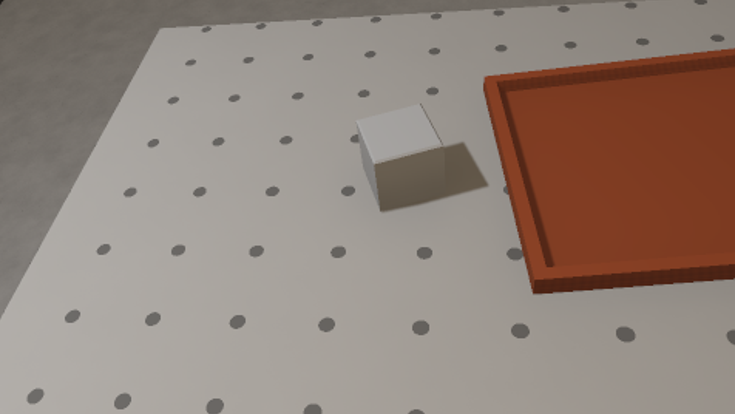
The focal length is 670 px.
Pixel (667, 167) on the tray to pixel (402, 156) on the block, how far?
15.9cm
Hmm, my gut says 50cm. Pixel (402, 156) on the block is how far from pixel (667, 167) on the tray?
15.9cm
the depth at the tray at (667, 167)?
40.4cm
